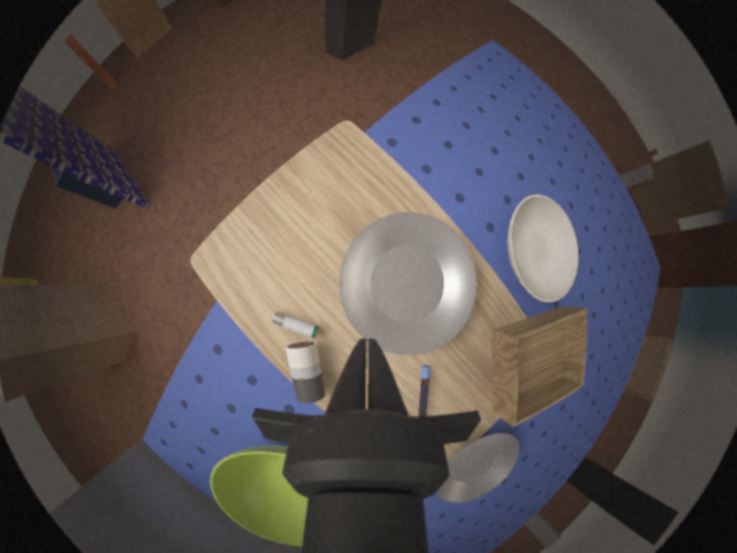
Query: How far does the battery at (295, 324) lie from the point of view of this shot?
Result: 249 mm
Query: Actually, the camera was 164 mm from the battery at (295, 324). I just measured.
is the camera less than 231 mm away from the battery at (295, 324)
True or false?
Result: true
